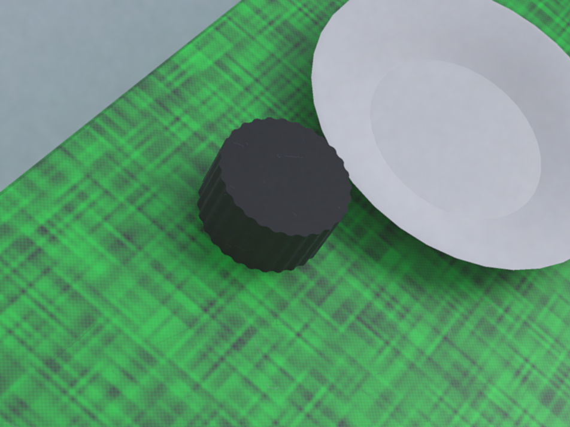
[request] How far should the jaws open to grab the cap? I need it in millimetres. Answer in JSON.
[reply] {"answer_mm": 56}
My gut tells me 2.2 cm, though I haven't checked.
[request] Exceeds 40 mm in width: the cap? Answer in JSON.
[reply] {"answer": true}
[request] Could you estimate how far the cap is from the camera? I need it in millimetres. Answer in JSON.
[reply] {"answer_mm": 521}
